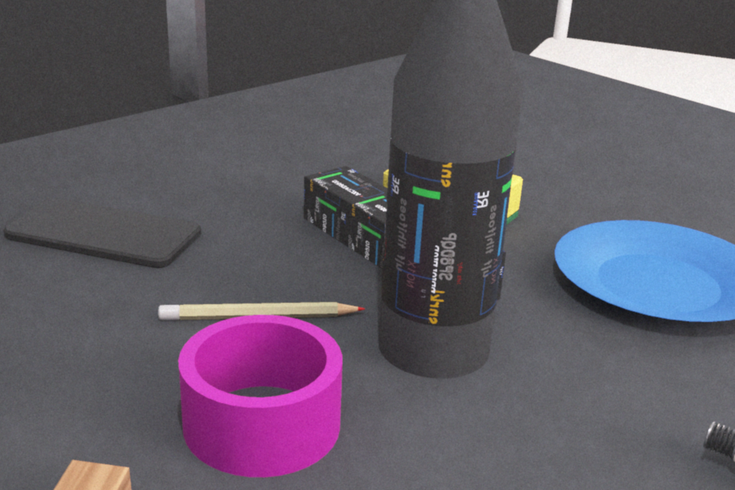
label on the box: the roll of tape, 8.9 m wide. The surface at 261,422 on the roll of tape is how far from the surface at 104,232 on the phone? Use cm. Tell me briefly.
roughly 32 centimeters
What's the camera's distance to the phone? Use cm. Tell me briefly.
75.1 centimeters.
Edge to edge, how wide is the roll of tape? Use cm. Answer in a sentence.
That 8.9 m doesn't fit this picture. I'd estimate 8.9 centimeters.
